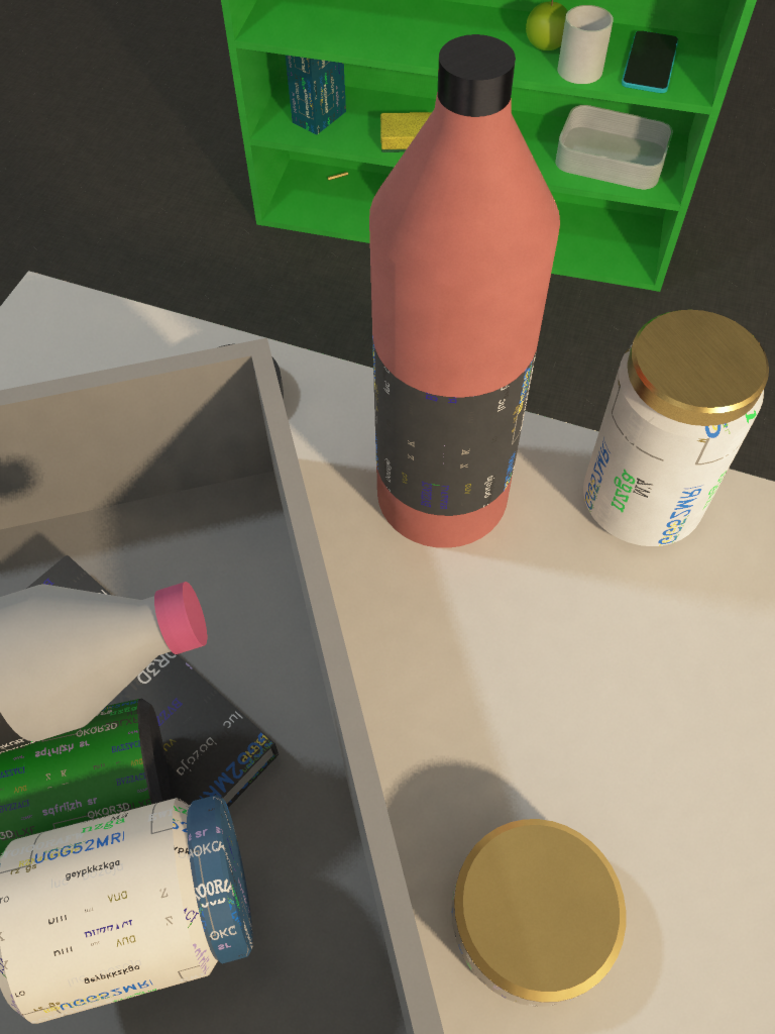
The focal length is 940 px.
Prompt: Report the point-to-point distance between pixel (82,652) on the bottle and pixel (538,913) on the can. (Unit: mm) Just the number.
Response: 253

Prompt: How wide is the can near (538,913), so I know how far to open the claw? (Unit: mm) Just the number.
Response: 86

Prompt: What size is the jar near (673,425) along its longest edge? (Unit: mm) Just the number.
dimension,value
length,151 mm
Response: 151

